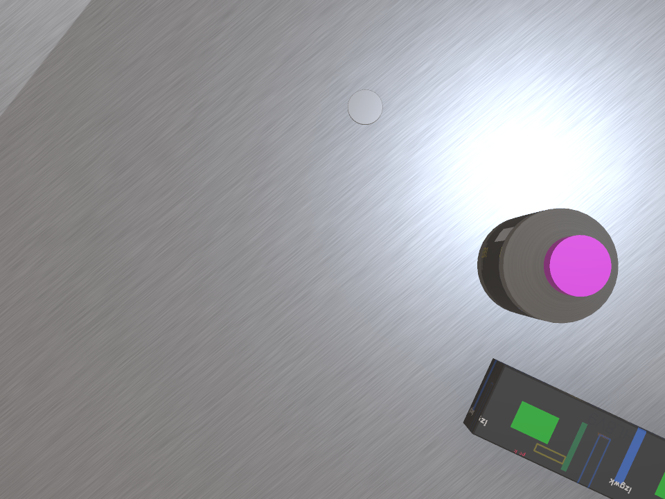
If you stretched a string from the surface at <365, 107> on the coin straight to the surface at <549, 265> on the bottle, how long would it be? Approx. 181mm
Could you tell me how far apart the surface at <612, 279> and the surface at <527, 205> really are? Approx. 107mm
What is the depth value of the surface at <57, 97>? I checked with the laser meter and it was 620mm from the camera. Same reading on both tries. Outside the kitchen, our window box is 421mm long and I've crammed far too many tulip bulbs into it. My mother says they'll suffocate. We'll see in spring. 620mm
